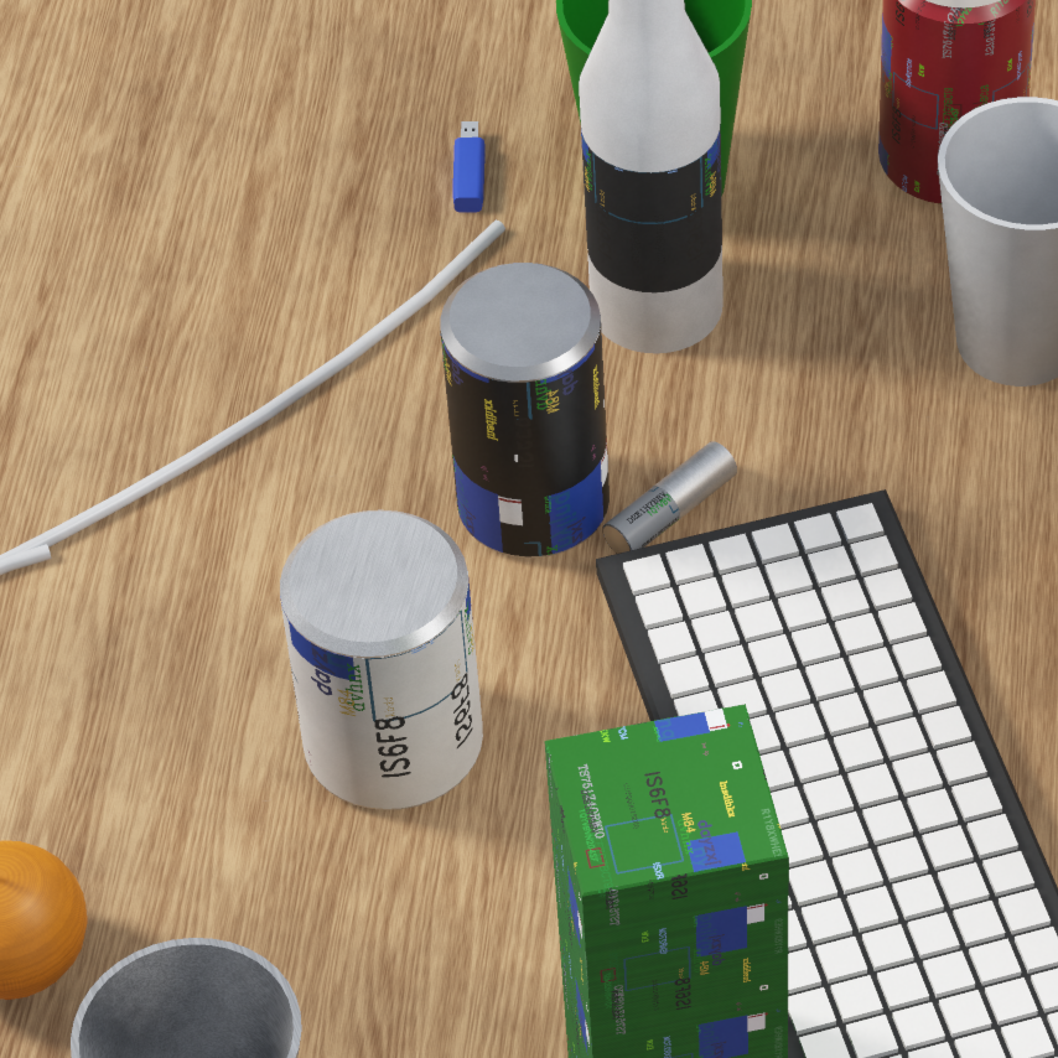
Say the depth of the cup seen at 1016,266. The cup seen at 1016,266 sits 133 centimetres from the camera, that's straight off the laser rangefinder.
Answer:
133 centimetres
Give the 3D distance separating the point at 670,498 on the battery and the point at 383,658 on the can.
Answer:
16 centimetres
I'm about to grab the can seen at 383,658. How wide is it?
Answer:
6 centimetres
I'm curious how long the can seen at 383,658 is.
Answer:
10 centimetres
